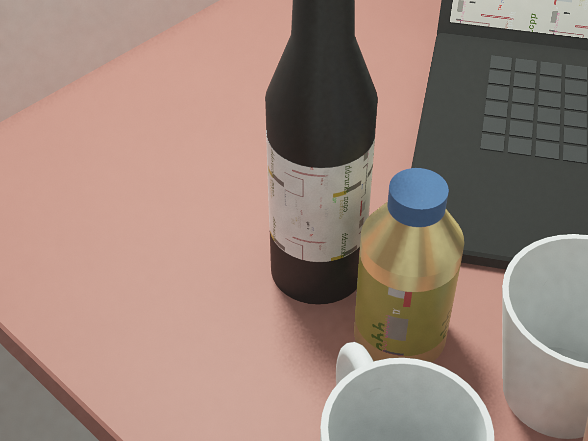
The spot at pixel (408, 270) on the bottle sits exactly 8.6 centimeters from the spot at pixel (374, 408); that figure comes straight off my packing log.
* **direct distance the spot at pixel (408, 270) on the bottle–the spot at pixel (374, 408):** 8.6 centimeters
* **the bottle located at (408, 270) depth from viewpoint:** 52.2 centimeters
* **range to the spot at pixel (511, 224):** 65.9 centimeters
